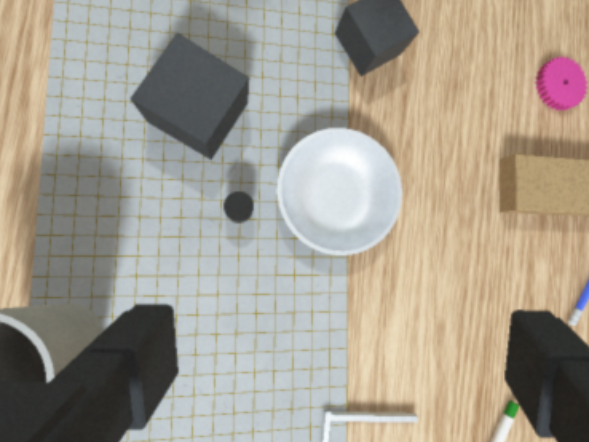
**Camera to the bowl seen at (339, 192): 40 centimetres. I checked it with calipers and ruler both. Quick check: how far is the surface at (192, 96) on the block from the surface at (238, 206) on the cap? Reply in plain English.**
Taking depth into account, the surface at (192, 96) on the block and the surface at (238, 206) on the cap are 9.2 centimetres apart.

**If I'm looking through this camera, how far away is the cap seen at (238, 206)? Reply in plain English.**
The camera sees the cap seen at (238, 206) at a depth of 35.8 centimetres.

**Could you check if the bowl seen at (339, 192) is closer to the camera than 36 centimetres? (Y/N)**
N

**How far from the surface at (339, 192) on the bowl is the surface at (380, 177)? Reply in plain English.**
From the surface at (339, 192) on the bowl to the surface at (380, 177) it is 4.1 centimetres.

